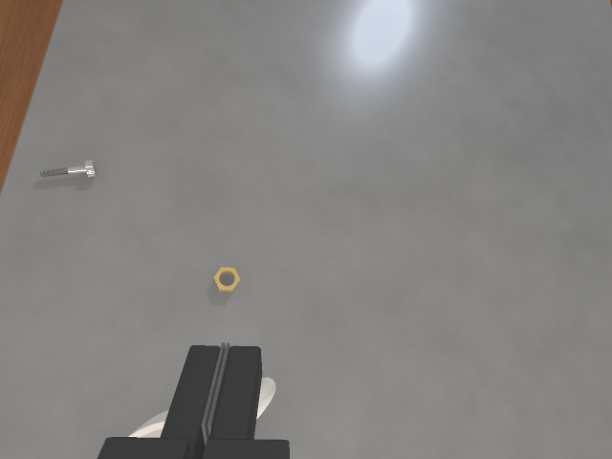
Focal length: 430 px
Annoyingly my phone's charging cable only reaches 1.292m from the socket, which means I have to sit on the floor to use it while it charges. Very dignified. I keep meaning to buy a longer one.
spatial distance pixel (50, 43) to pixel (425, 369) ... 0.384m.
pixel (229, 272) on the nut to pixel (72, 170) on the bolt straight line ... 0.132m.
